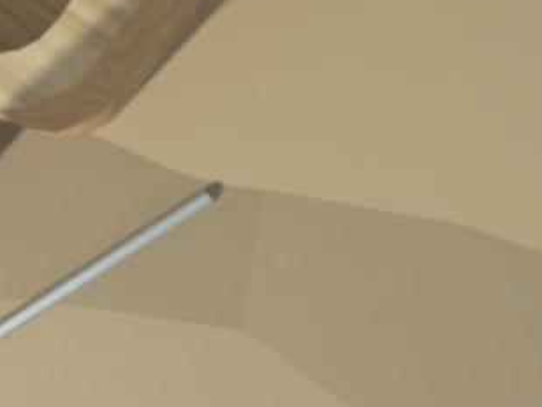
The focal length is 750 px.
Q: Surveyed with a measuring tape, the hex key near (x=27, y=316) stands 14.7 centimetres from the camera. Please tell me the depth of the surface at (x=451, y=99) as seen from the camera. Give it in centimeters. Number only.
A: 16
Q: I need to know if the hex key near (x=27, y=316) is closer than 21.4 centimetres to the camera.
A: Yes.
